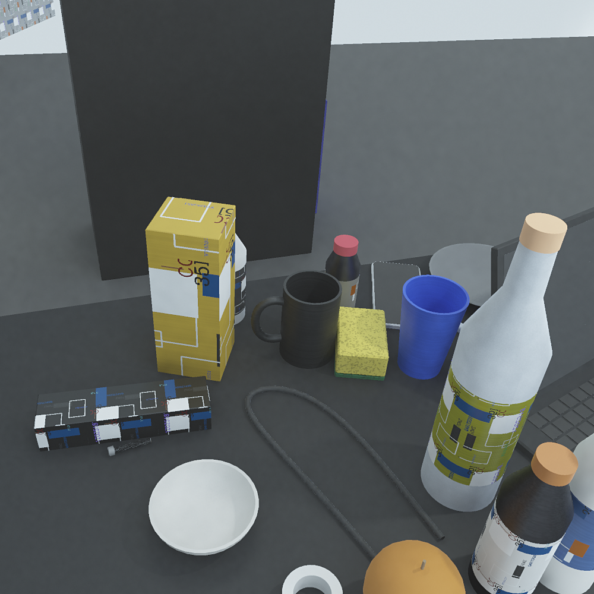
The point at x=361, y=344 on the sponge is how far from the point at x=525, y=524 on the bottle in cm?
about 31 cm
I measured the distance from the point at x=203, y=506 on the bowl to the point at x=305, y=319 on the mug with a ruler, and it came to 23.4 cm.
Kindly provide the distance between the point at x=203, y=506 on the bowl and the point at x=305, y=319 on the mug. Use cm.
23.4 cm
